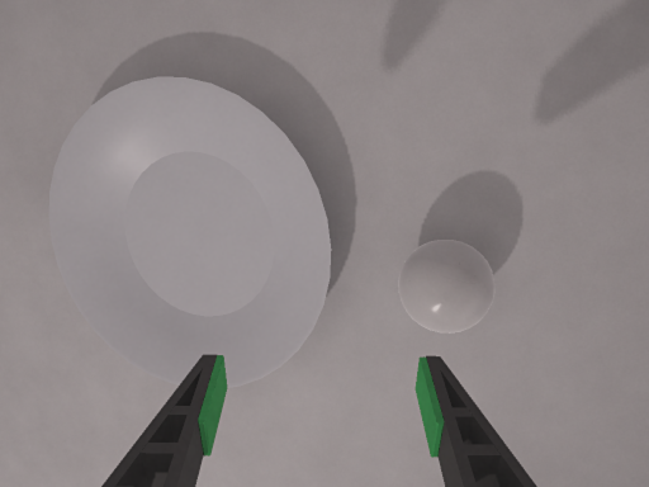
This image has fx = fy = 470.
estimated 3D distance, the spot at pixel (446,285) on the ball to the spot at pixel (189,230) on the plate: 15 cm
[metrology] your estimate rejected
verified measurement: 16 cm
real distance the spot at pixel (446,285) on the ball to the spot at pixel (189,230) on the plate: 16 cm
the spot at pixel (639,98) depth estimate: 21 cm
